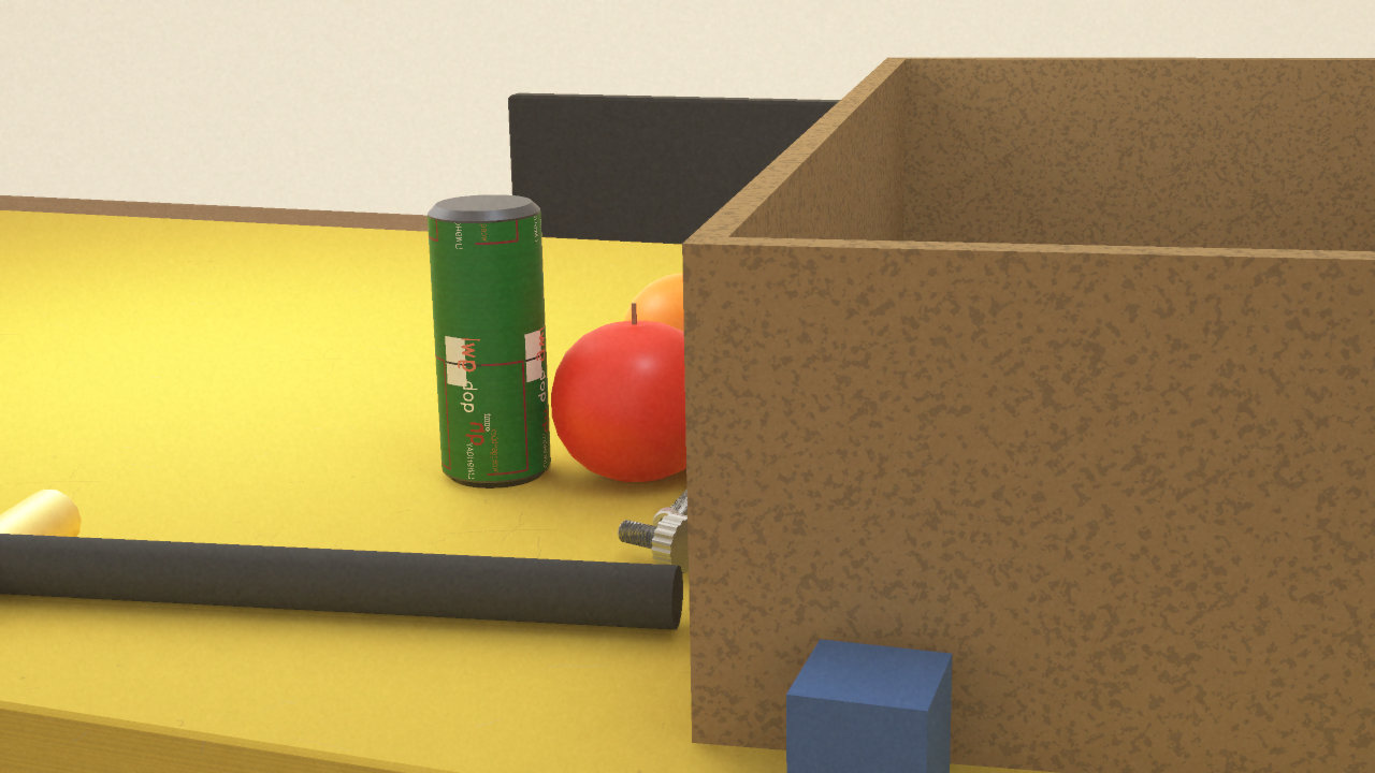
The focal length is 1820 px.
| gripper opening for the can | 51 millimetres |
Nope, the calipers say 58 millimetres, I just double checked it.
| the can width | 58 millimetres |
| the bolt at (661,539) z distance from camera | 848 millimetres |
